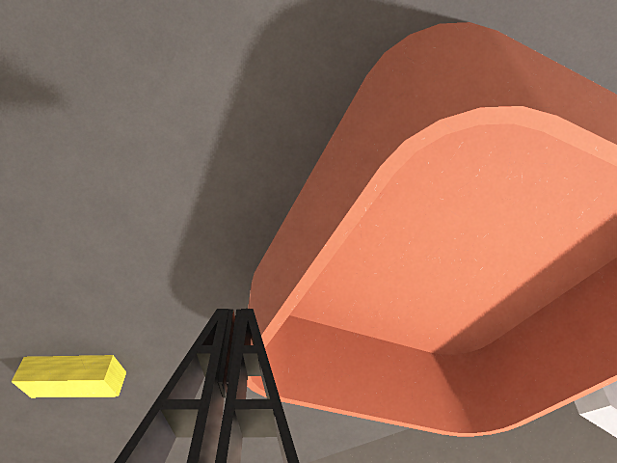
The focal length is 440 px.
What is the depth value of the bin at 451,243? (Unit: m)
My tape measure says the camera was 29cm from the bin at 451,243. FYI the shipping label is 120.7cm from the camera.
0.29 meters
